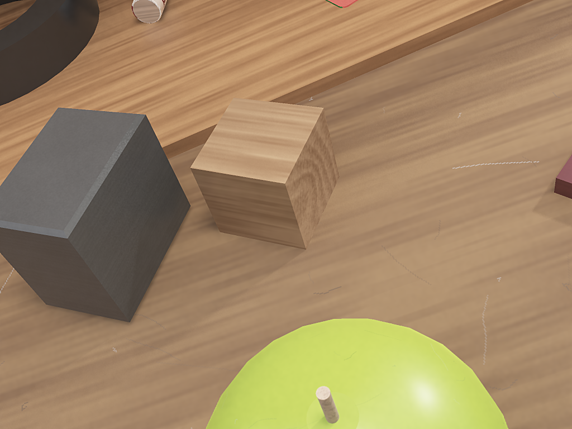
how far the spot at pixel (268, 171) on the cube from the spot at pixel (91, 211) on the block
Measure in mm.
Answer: About 54 mm, straight-line.
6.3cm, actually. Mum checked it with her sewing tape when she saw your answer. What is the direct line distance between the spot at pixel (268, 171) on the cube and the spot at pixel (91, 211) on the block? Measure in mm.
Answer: You said it's 63 mm.
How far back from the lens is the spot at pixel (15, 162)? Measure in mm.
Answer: 332 mm from the camera.
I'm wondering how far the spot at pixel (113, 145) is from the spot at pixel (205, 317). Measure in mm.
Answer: I get 72 mm.
